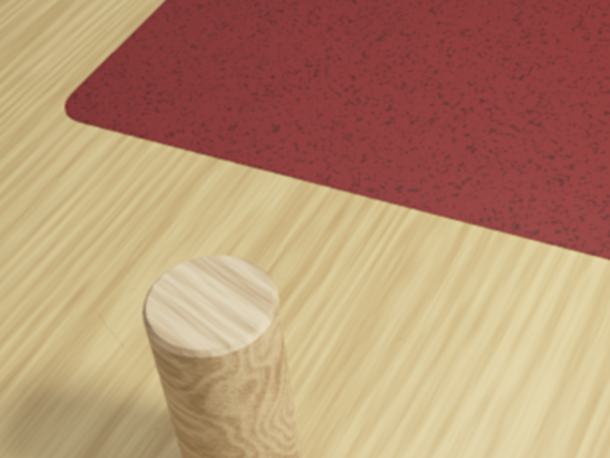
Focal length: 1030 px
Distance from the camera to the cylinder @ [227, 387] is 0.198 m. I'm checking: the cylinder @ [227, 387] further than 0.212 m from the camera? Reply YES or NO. NO
